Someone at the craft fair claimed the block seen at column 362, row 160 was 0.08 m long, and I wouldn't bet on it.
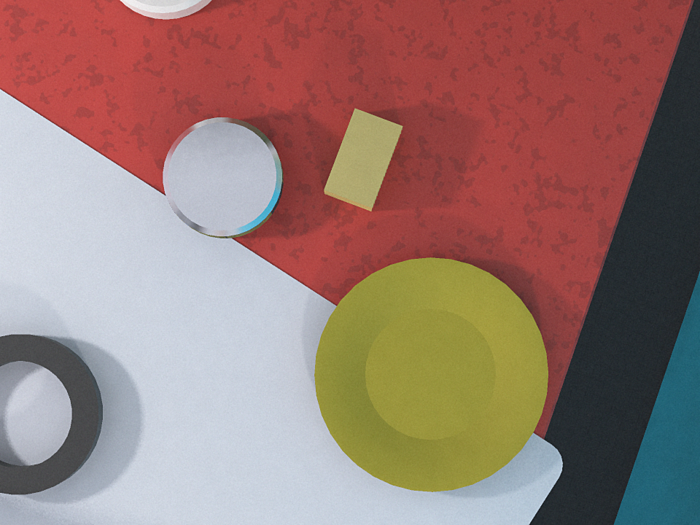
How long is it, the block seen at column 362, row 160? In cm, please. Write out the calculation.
Distance ≈ 139.3 cm
Edges: (347, 201), (378, 117)
Size in the image = √((378 − 347)² + (201 − 117)²) = 90 px
Focal length ≈ 1960 px
True size = distance × size in the image / focal length = 139.3 × 90 / 1960 = 6.4 cm
